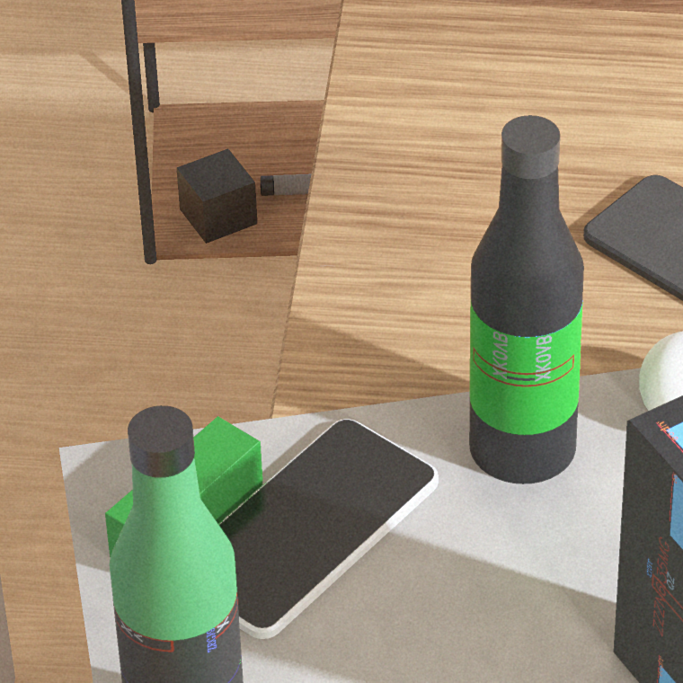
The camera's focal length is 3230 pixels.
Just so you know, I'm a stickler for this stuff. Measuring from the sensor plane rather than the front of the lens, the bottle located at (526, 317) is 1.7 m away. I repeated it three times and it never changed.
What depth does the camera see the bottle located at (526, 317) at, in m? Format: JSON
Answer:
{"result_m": 1.7}
